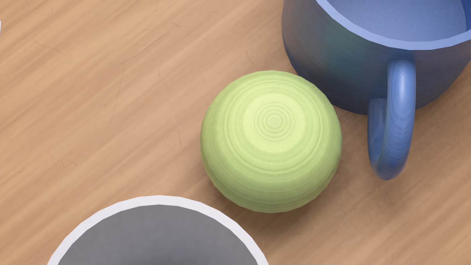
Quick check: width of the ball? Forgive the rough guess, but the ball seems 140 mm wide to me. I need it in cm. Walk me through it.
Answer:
Depth ≈ 32.1 cm
Endpoints: (220, 91), (321, 191)
Apparent size = sqrt((321 - 220)^2 + (191 - 91)^2) = 142 px
Focal length ≈ 860 px
Physical size = depth * apparent size / focal length = 32.1 * 142 / 860 = 5.3 cm
